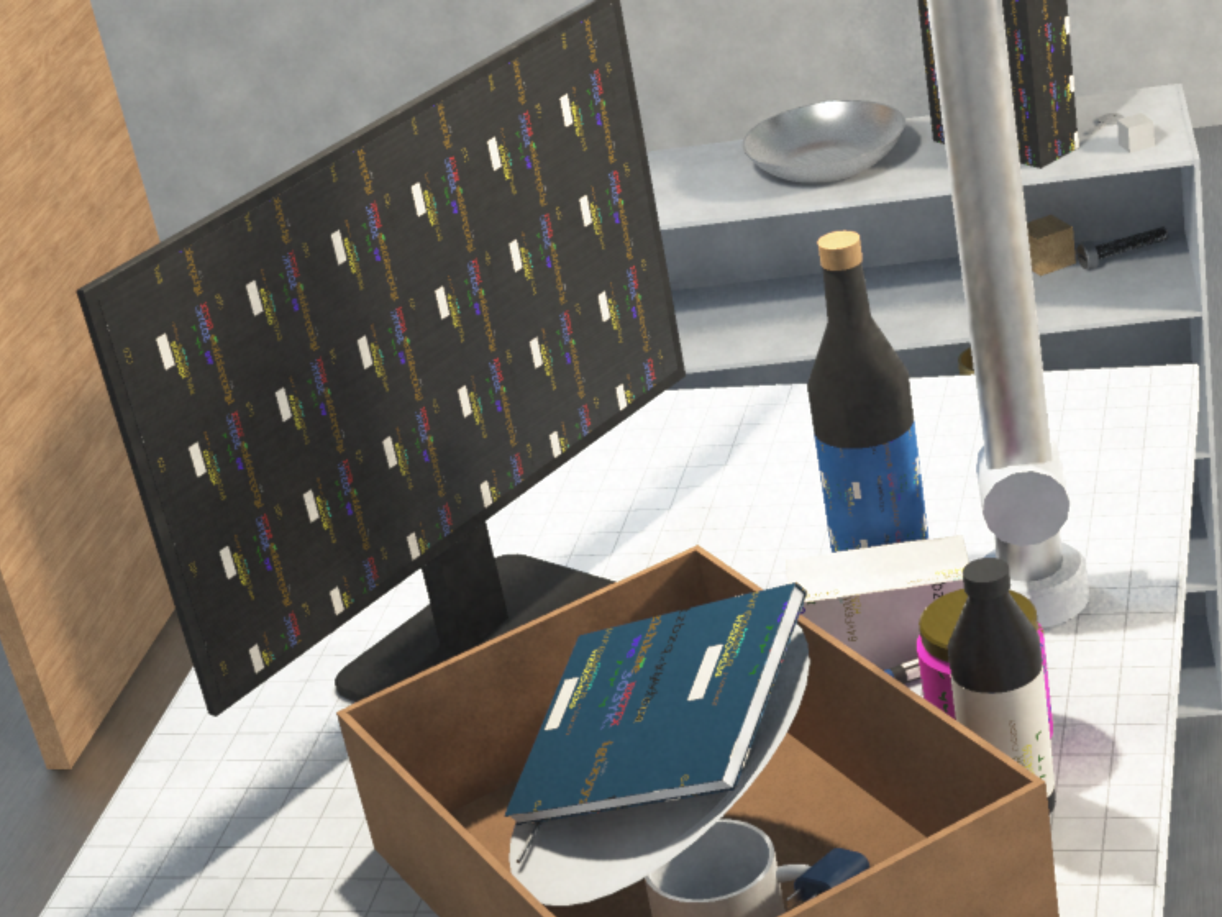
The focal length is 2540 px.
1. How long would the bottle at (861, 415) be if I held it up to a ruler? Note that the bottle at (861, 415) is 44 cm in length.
44 cm
